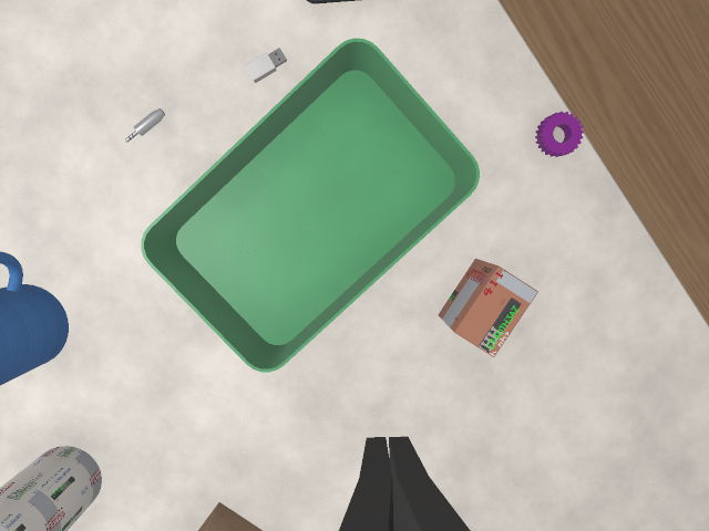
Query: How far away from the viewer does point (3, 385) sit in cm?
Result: 46.7
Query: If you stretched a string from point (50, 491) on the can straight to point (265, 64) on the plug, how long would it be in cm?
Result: 40.4
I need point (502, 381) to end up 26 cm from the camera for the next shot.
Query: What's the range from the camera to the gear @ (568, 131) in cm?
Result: 44.5
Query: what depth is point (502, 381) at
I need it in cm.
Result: 47.7
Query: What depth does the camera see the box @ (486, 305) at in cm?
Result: 39.5
